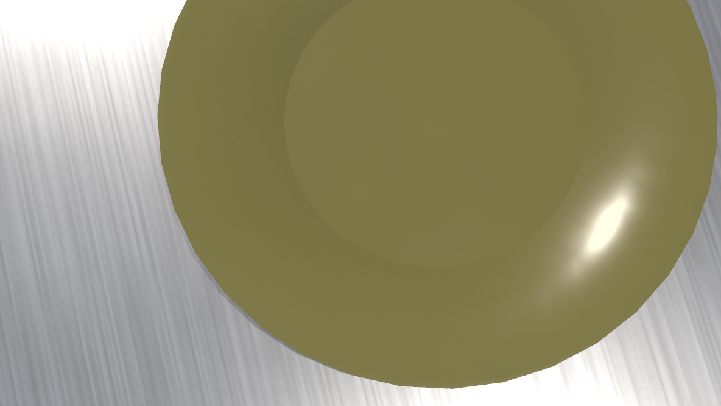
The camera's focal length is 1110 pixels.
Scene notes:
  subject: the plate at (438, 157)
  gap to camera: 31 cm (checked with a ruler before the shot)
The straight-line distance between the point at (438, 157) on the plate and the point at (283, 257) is 5.2 cm.
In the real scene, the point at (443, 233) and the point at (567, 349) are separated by 4.7 cm, point to point.
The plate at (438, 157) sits 31 cm from the camera.
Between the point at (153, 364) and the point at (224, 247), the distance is 3.9 cm.
